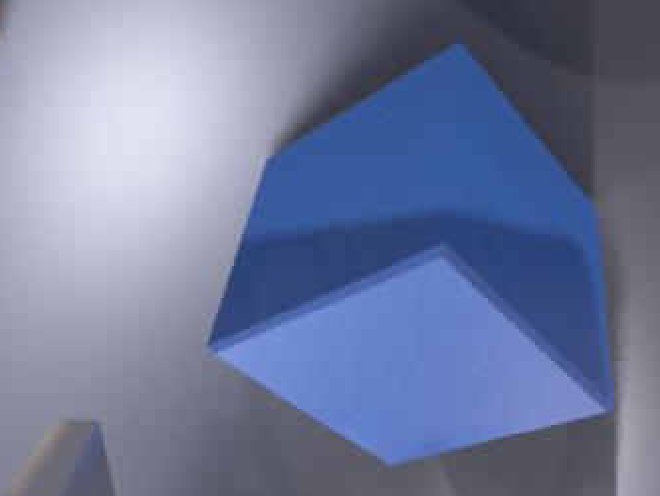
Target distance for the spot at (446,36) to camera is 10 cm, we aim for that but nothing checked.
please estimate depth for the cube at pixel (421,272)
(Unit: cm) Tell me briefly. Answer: The camera is 11 cm from the cube at pixel (421,272).
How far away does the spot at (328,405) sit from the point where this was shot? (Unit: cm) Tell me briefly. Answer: Approximately 14 cm.
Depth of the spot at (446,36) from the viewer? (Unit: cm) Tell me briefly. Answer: It's 14 cm away.
